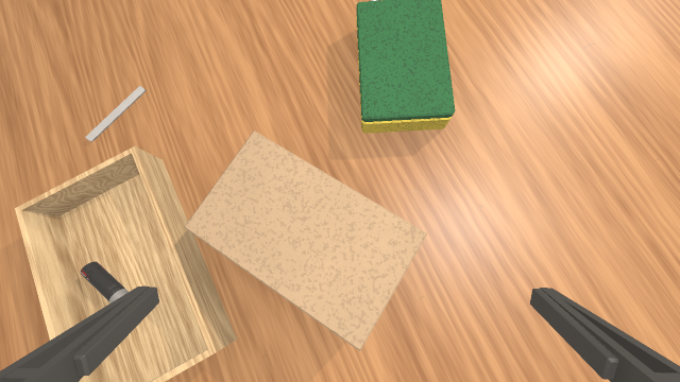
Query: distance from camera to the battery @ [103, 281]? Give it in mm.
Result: 187
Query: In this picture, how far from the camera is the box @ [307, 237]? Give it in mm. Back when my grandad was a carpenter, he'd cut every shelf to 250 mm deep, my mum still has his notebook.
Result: 147
